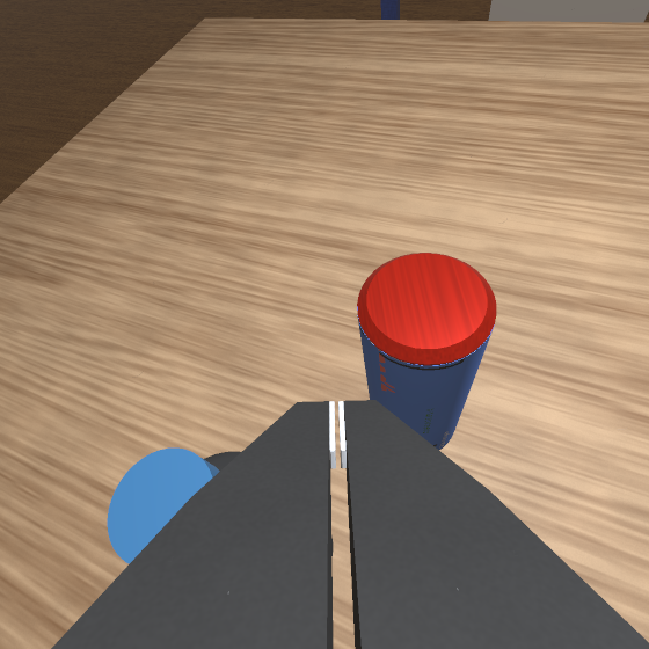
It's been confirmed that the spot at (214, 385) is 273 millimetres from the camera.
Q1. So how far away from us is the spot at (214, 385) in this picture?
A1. That's given as 273 millimetres.

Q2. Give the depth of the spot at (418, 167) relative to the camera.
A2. 360 millimetres.

